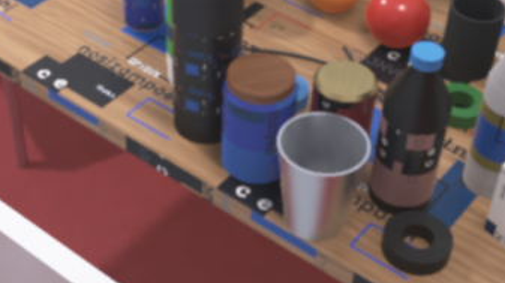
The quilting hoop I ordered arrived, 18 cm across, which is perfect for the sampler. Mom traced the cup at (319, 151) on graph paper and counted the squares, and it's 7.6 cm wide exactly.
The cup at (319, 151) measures 7.6 cm across.
